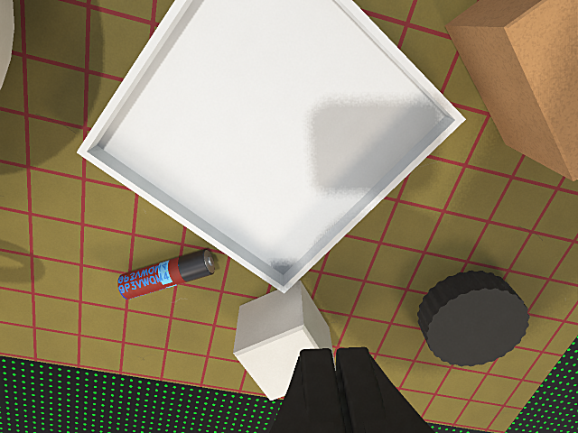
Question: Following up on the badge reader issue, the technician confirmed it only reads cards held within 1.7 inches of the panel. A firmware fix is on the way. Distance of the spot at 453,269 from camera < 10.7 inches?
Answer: yes

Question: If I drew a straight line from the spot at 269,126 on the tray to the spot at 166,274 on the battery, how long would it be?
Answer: It's about 3.7 inches.

